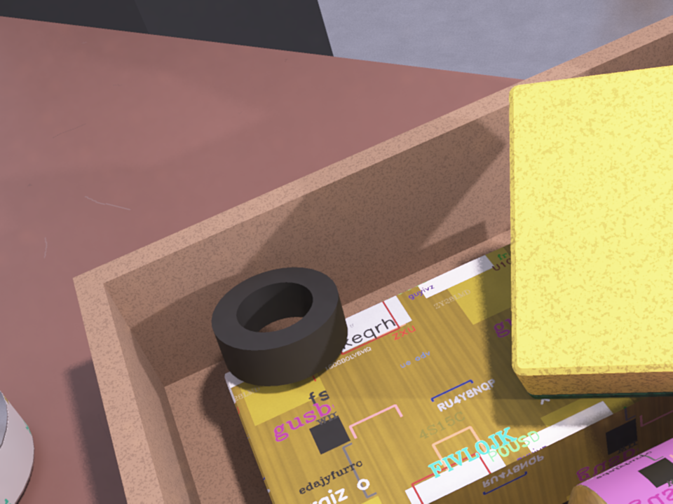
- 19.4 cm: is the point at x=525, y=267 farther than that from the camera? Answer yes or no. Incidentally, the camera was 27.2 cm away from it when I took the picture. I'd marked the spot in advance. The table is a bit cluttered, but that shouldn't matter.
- Yes.
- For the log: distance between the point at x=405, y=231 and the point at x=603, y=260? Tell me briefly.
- Straight line: 11.4 cm.
